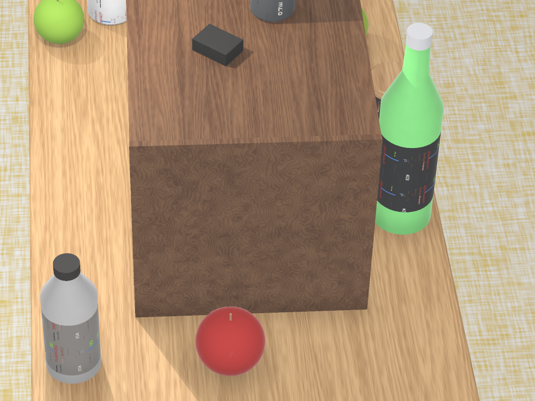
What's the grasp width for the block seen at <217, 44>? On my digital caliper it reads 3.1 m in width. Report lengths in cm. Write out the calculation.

3.1 m can't be right, so I'll go by the picture.
Distance from the camera ≈ 222.1 cm
Edge pixels: (210, 59), (224, 30)
Apparent size = √((224 − 210)² + (59 − 30)²) = 32 px
Focal length ≈ 1930 px
True size = distance from the camera × apparent size / focal length = 222.1 × 32 / 1930 = 3.7 cm
